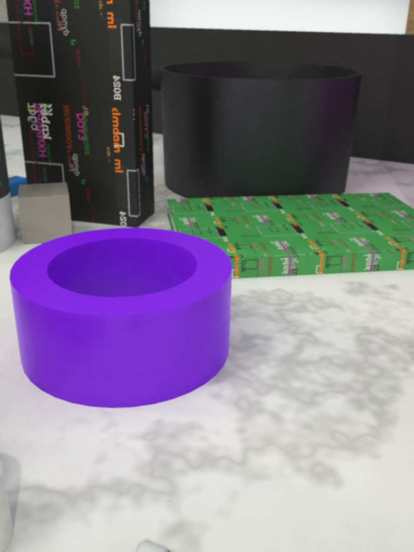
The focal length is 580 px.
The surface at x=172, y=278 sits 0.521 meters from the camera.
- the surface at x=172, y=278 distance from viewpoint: 0.521 meters.
